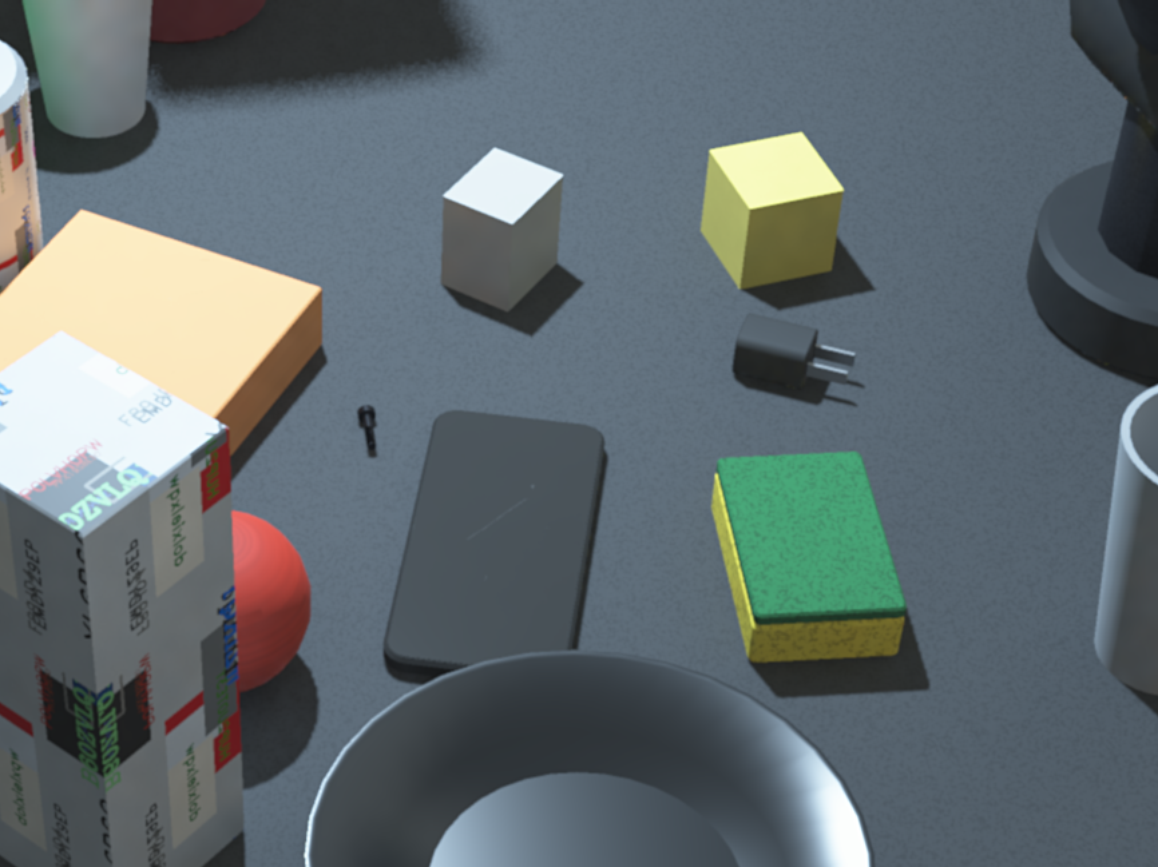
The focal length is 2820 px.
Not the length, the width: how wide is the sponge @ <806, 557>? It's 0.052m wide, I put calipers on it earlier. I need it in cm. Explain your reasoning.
Physical span ≈ 5.2 cm, as given
Answer: 5.2 cm
